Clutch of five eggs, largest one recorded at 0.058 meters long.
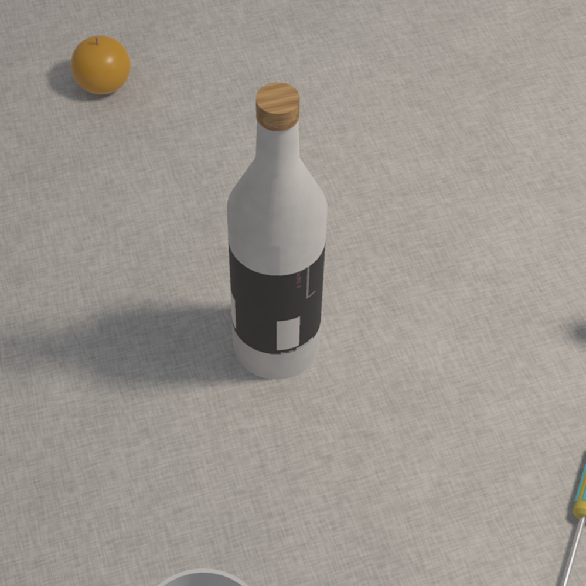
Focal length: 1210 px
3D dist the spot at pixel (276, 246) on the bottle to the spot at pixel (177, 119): 0.373 meters
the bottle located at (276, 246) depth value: 0.894 meters
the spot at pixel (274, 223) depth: 0.884 meters
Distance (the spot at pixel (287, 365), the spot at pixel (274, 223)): 0.183 meters
